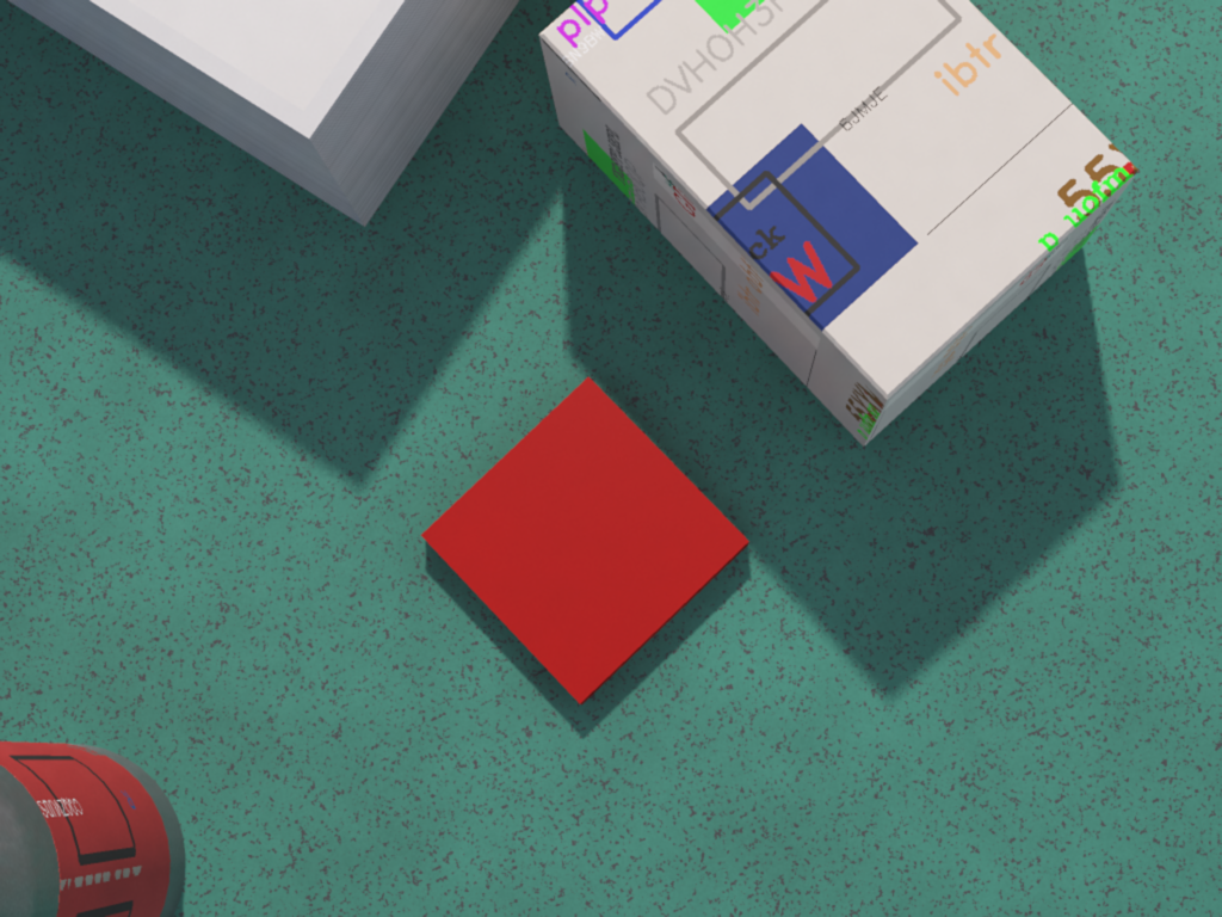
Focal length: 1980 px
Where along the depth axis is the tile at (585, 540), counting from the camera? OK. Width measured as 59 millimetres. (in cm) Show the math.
Physical size = 5.9 cm (given)
Edge pixels: (501, 619), (669, 460)
Size in pixels = sqrt((669 - 501)^2 + (619 - 460)^2) = 231 px
Depth = focal length * physical size / size in pixels = 1980 * 5.9 / 231 = 50.6 cm
